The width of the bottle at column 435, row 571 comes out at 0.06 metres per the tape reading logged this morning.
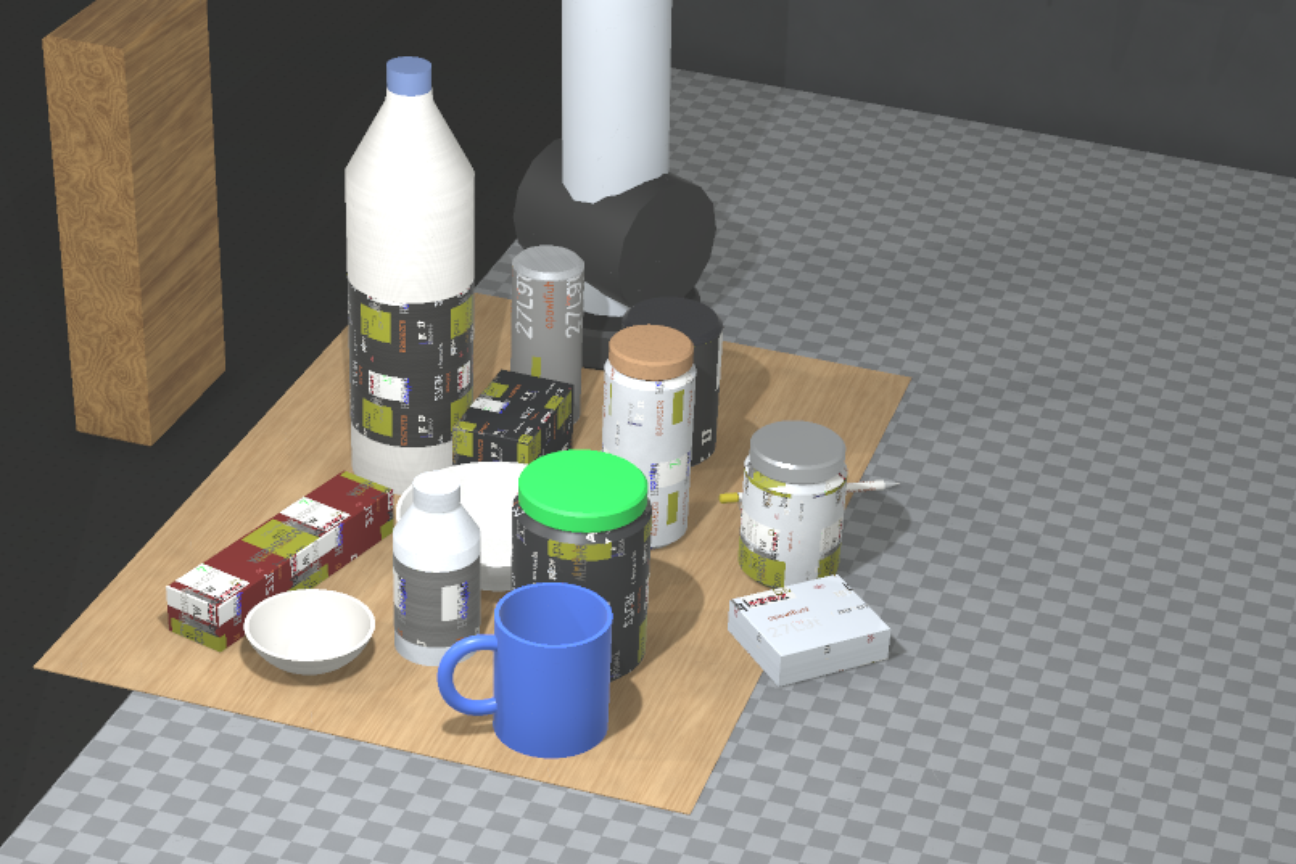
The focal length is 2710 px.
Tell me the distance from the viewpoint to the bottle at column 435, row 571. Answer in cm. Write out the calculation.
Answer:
True size ≈ 6.0 cm (given)
Edge pixels: (393, 568), (480, 568)
Apparent size = 480 − 393 = 87 px
Distance from the camera = focal length × true size / apparent size = 2710 × 6.0 / 87 = 186.9 cm
